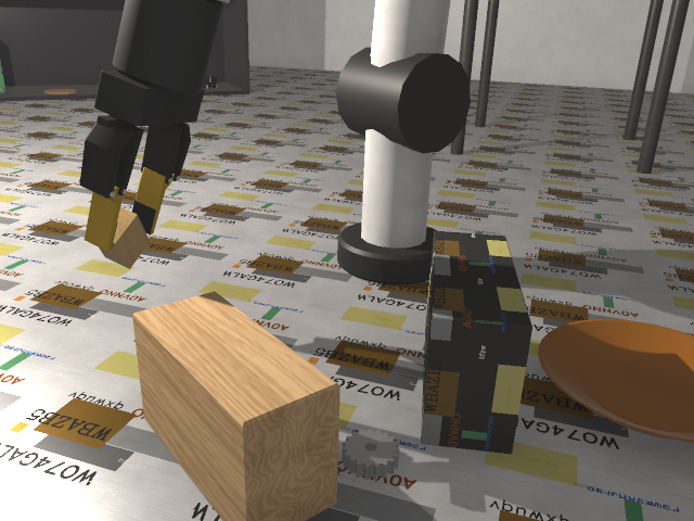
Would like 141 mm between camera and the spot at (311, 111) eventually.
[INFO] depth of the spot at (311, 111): 1845 mm
